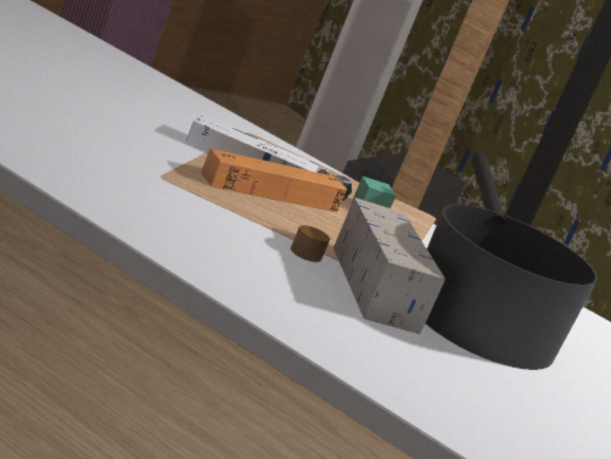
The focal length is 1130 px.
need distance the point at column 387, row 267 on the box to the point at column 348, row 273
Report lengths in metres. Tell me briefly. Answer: Estimated: 0.12 m.
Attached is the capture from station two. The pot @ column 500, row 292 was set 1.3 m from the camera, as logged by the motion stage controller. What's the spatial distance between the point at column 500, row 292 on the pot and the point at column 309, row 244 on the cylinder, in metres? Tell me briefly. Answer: I get 0.25 m.
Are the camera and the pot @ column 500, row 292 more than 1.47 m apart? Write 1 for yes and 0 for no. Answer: 0
